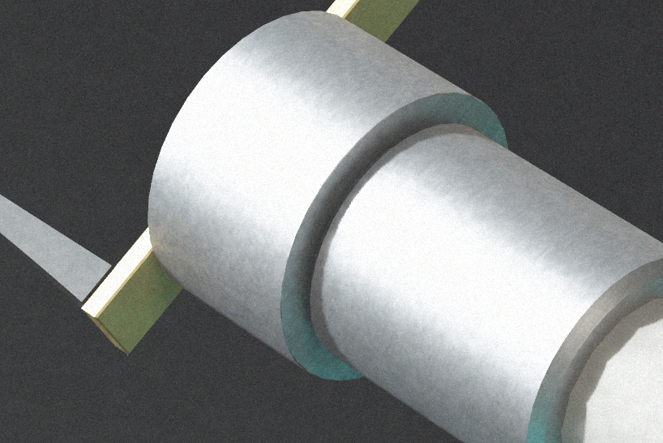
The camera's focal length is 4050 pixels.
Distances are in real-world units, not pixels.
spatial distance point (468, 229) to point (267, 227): 2.1 inches
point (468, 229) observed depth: 38.4 inches
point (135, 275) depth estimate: 40.7 inches
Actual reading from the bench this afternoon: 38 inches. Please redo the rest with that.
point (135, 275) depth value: 38 inches
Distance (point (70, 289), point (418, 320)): 4 inches
